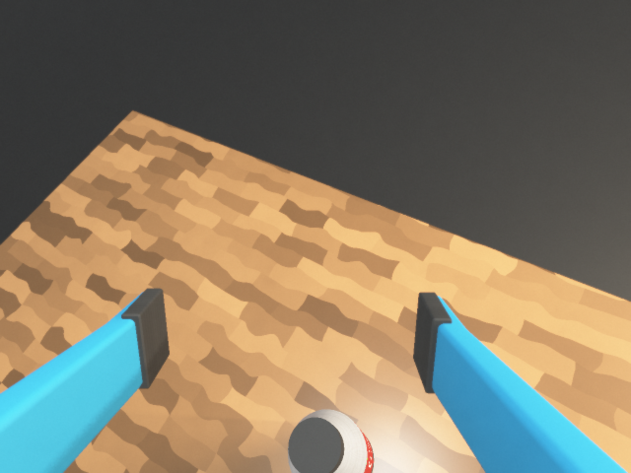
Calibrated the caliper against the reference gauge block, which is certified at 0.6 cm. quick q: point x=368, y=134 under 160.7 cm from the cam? yes
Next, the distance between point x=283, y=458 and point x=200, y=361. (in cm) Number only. 11.9
